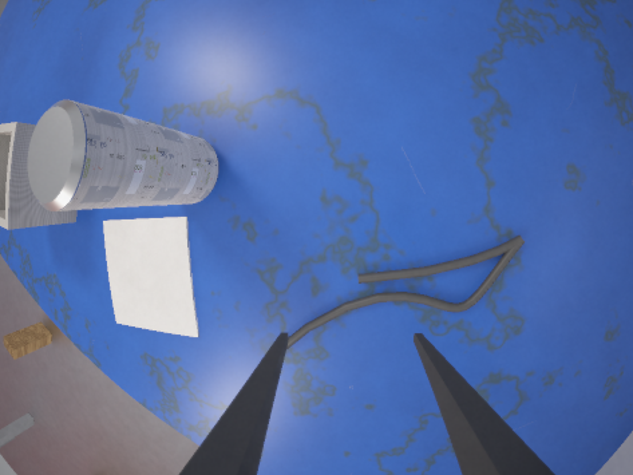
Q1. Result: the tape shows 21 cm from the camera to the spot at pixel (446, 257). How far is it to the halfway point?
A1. 10.5 cm

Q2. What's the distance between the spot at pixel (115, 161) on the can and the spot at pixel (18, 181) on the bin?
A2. roughly 18.1 cm

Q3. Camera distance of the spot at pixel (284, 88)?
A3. roughly 21.8 cm

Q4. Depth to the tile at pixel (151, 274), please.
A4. roughly 25.5 cm

